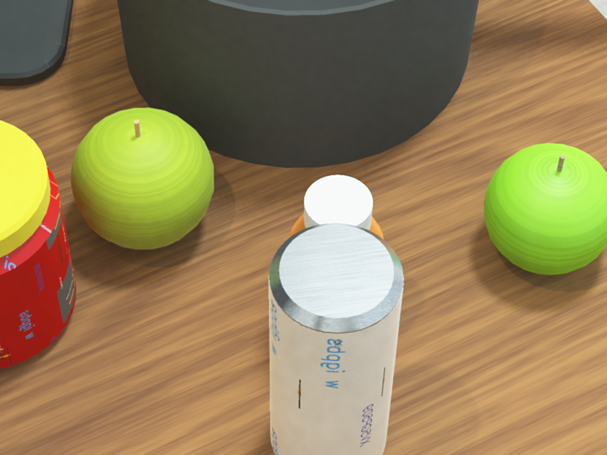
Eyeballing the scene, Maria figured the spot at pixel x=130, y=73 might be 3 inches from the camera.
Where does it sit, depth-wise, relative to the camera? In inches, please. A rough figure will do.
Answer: 33 inches.
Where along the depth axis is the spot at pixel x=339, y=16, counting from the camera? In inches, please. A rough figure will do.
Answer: 28 inches.
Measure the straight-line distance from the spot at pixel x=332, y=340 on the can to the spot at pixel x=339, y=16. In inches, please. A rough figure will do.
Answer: 7 inches.
